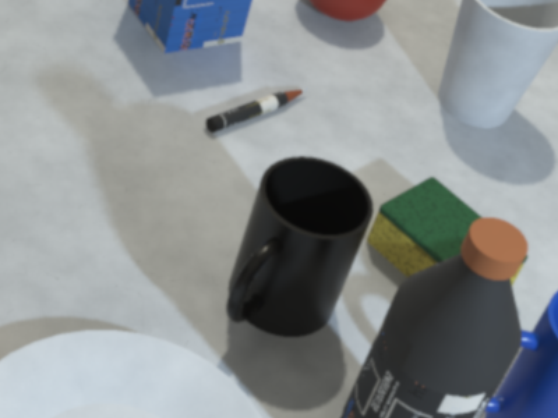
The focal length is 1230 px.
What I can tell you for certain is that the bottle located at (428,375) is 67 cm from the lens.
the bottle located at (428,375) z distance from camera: 67 cm
